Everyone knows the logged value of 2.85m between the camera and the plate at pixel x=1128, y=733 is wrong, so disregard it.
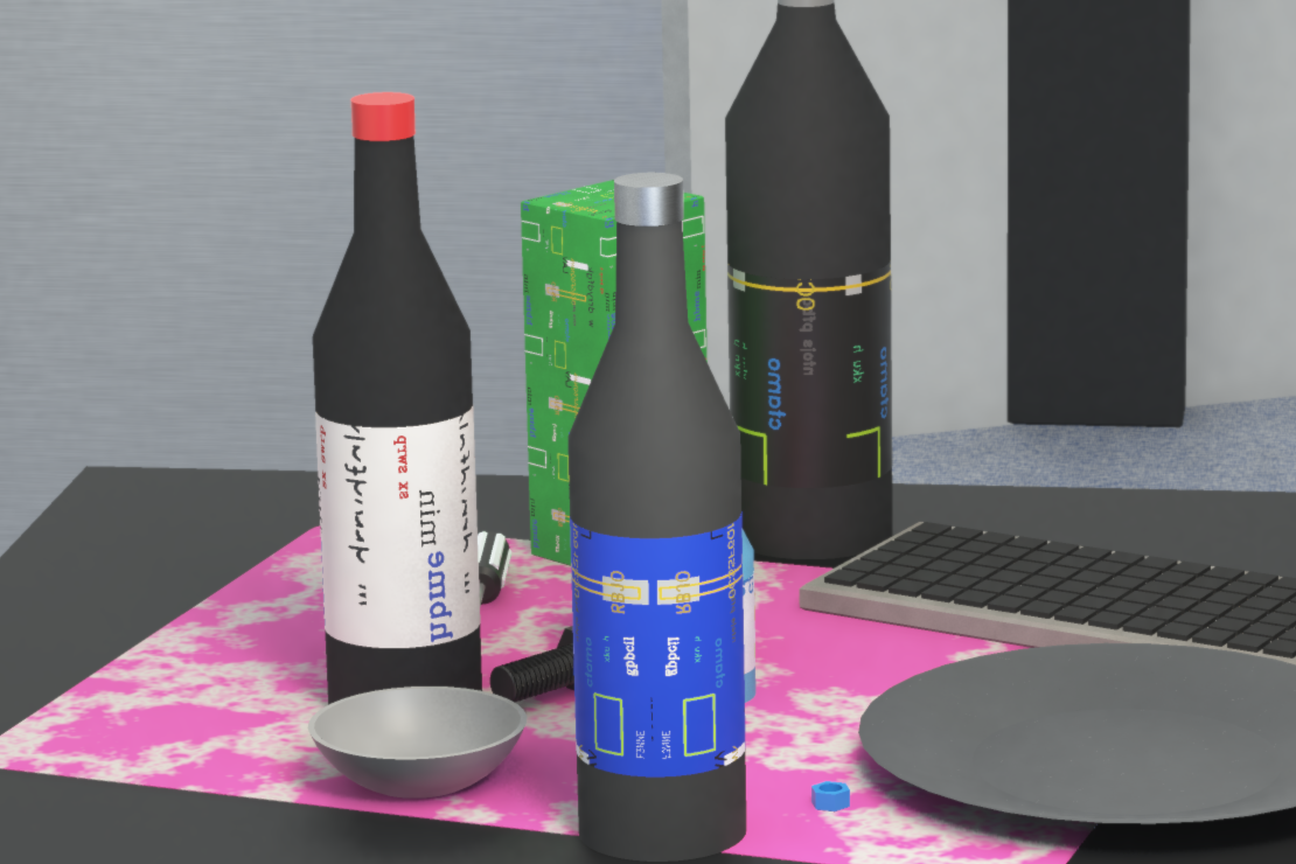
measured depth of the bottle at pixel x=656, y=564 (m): 1.99
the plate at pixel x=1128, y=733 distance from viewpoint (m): 2.16
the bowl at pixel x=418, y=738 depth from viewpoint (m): 2.16
